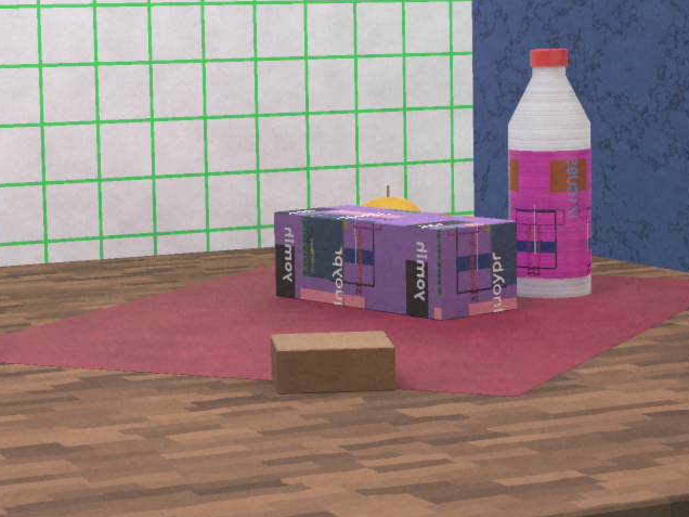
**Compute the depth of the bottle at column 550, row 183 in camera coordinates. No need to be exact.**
Roughly 166 cm.

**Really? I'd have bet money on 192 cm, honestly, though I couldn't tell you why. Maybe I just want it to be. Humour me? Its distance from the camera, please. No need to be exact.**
Roughly 166 cm.

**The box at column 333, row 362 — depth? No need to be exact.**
Roughly 128 cm.

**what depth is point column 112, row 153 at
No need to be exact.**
Roughly 198 cm.

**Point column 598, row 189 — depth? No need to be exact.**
Roughly 605 cm.

